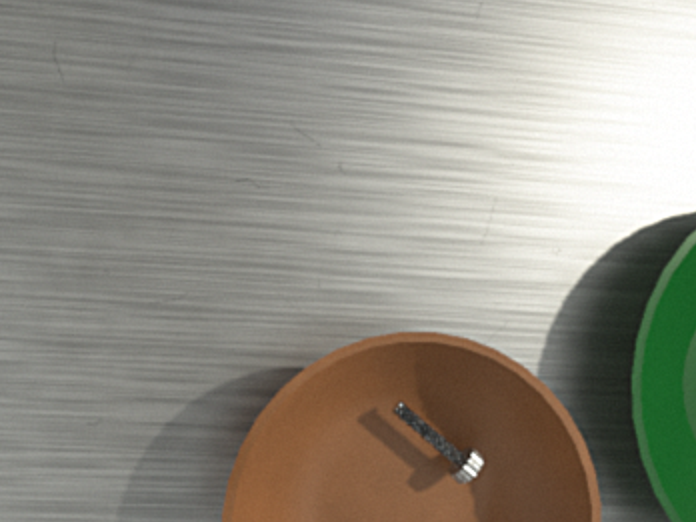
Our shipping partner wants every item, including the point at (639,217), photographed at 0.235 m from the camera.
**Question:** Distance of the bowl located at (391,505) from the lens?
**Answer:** about 0.241 m

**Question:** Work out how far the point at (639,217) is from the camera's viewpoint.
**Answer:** about 0.272 m

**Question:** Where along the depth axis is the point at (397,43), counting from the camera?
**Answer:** about 0.259 m

